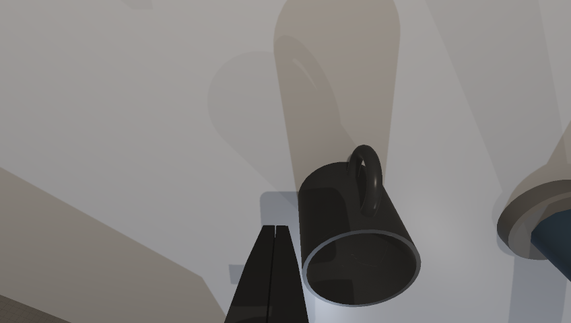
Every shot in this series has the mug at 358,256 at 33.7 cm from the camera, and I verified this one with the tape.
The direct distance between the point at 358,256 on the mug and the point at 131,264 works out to 34.8 cm.
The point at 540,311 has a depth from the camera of 48.8 cm.
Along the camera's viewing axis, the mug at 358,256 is 33.7 cm out.
